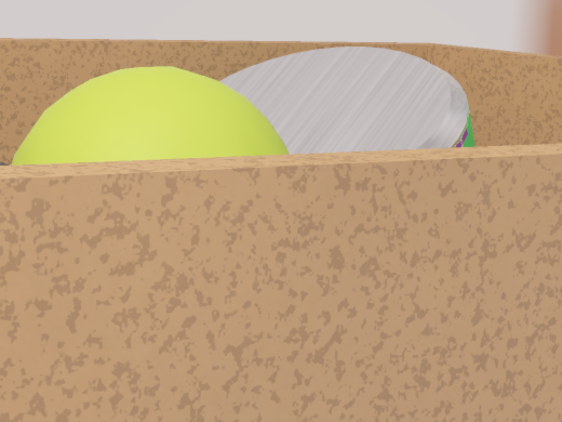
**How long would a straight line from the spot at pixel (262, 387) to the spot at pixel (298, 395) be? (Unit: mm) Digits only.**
6

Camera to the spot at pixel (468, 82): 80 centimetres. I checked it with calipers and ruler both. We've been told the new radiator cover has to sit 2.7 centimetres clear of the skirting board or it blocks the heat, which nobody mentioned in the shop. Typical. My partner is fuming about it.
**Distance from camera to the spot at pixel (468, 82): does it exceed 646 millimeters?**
yes

